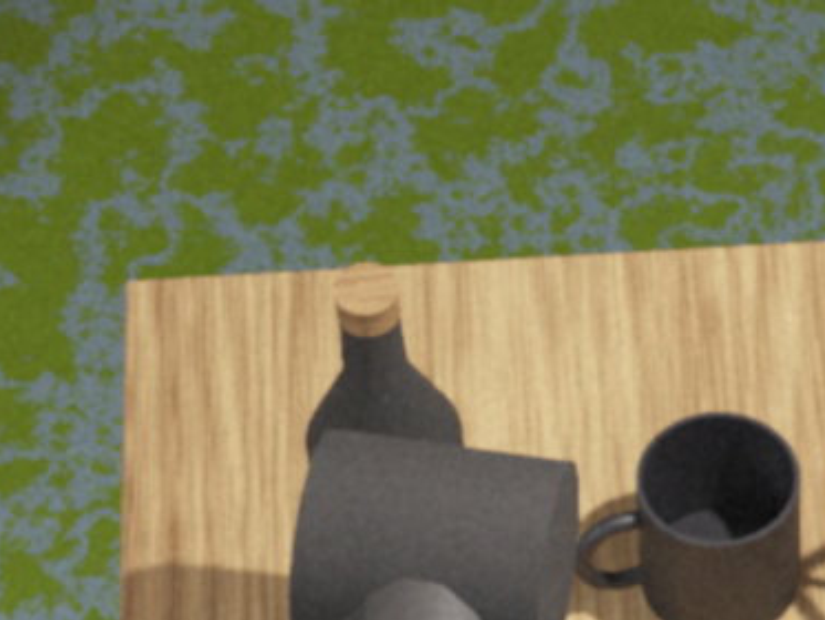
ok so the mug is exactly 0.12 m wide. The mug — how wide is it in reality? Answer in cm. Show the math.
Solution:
True size ≈ 12.0 cm, as given
No estimate is needed, so the answer is 12.0 cm.
